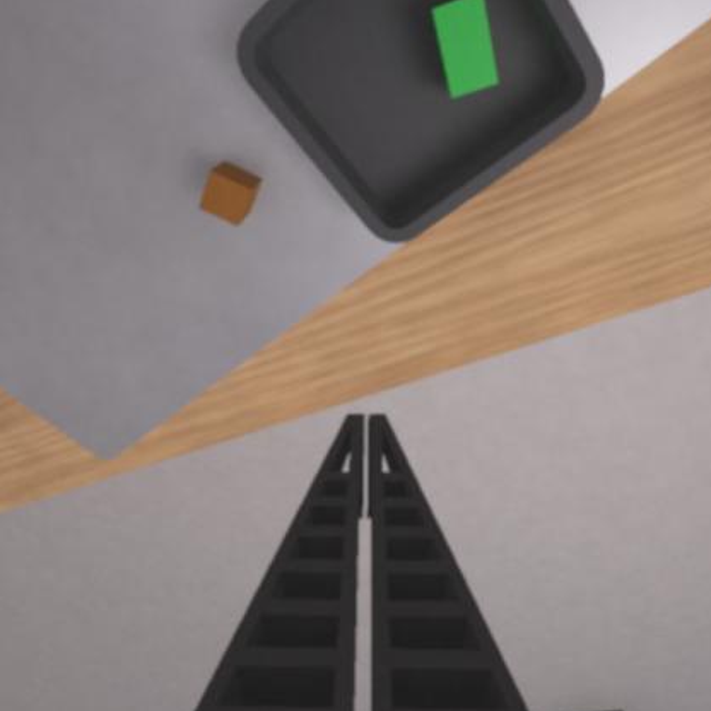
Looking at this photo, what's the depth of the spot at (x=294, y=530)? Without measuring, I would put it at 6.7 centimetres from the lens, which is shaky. Approx. 10.7 centimetres
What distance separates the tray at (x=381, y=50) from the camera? Approx. 21.1 centimetres
